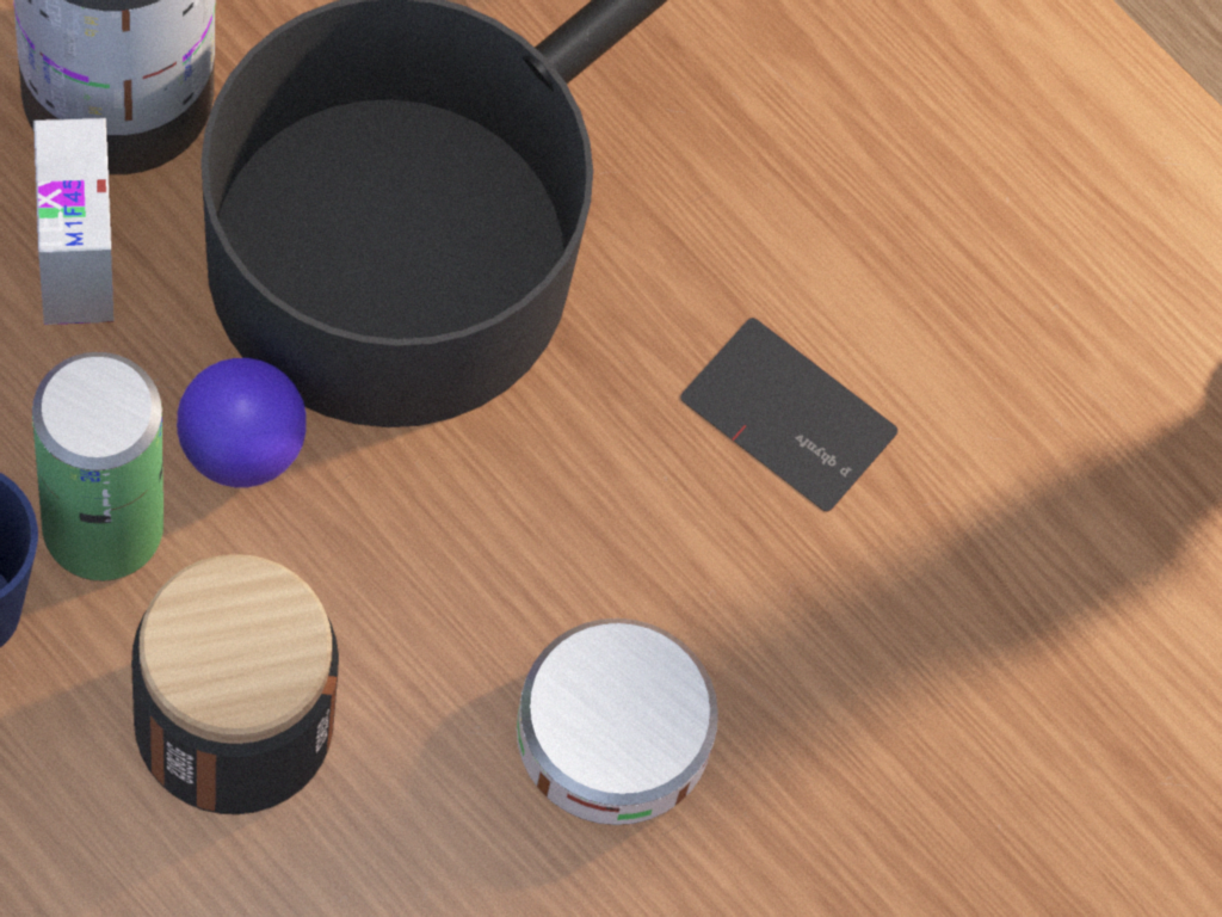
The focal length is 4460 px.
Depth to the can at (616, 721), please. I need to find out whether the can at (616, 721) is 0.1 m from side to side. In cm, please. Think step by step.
Actual size ~ 8.4 cm
Edges: (520, 697), (711, 745)
Size in the image = sqrt((711 - 520)**2 + (745 - 697)**2) = 197 px
Depth = focal length * actual size / size in the image = 4460 * 8.4 / 197 = 190.2 cm
